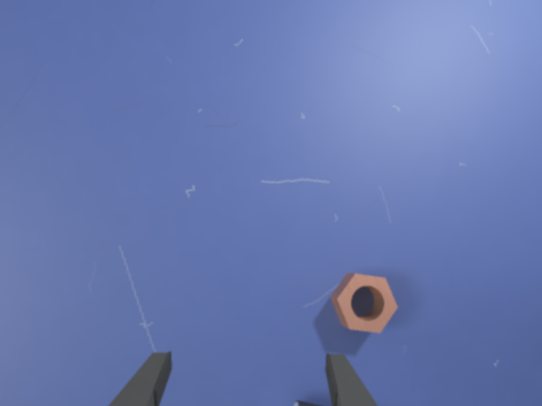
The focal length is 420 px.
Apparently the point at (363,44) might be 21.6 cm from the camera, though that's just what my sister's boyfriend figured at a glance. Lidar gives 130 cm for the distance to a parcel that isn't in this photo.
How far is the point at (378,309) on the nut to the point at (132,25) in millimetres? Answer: 239 mm
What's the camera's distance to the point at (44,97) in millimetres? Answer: 258 mm
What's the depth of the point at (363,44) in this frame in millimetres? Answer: 287 mm
